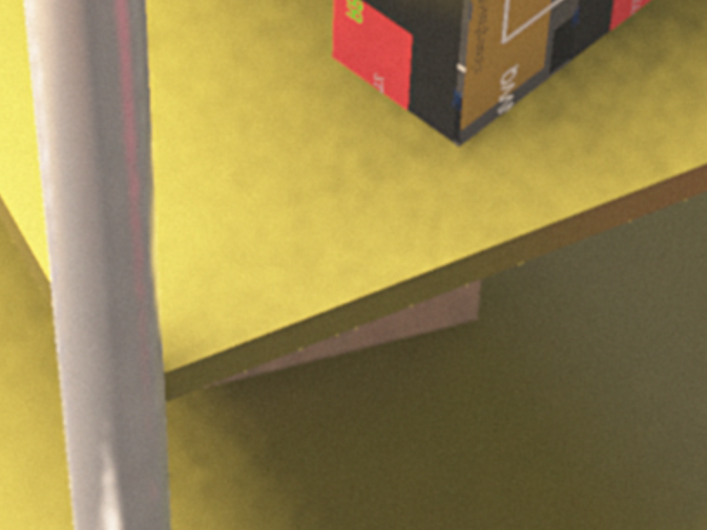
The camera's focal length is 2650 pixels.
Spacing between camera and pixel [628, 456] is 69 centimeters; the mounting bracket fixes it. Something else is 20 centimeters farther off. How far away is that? 89 centimeters.
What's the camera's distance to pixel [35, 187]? Around 48.2 centimeters.
